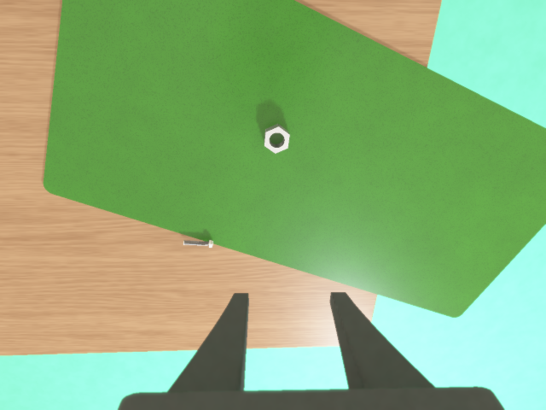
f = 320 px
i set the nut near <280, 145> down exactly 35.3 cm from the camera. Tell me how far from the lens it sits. No need to estimate: it's 35.3 cm.
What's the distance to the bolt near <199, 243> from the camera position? 41 cm.
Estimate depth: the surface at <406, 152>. That's 37.3 cm.
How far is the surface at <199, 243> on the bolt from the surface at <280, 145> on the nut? Straight line: 16.3 cm.
